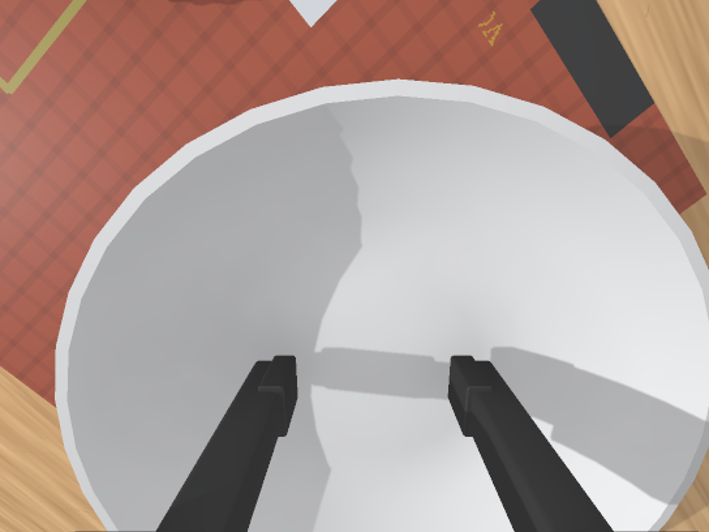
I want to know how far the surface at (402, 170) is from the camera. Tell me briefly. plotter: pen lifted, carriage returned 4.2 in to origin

Somewhere near 3.6 in.

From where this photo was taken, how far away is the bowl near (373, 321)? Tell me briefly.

It's 4.7 in away.

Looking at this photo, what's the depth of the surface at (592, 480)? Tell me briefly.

Estimated at 4.4 in.

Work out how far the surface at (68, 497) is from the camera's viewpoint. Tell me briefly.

Looks like 5.7 in.

